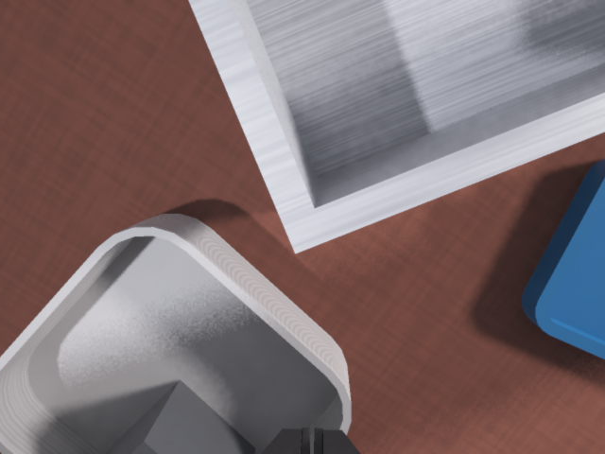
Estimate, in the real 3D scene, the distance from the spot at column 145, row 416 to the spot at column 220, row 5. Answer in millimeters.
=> 147
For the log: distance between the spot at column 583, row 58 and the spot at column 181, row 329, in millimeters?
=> 165
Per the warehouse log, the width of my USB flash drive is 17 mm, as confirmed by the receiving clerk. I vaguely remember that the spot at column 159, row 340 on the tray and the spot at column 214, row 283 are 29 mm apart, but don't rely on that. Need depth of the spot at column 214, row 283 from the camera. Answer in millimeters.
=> 182
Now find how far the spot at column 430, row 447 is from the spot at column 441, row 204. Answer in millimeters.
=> 93
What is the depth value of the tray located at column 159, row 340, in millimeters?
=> 186
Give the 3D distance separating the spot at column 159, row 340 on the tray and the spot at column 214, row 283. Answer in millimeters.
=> 30
